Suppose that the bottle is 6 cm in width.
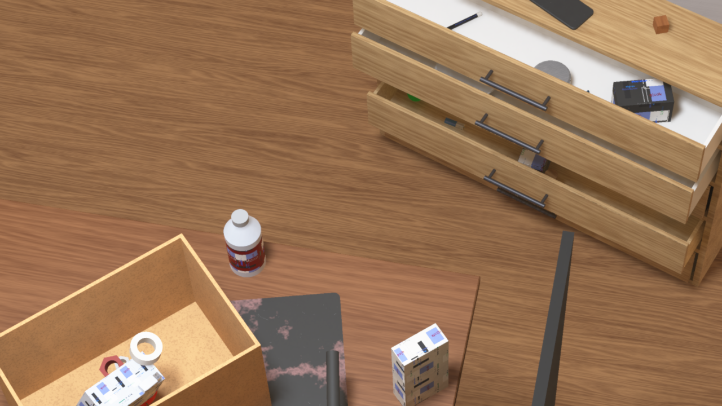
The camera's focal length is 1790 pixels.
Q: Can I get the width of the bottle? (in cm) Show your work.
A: Actual size ≈ 6.0 cm, as given
So the width is 6.0 cm.
